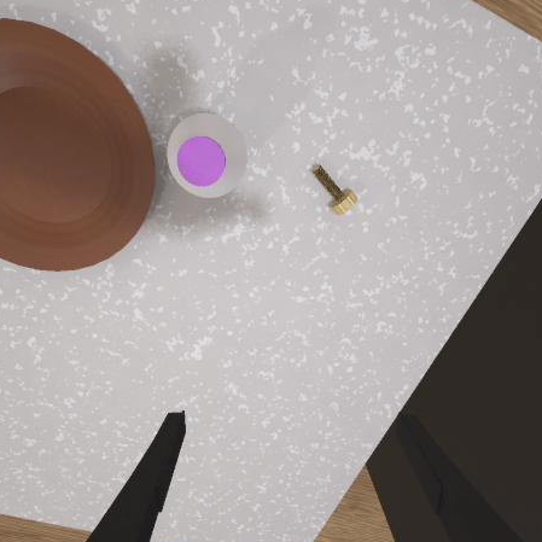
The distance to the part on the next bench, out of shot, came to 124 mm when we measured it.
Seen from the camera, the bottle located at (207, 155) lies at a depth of 238 mm.
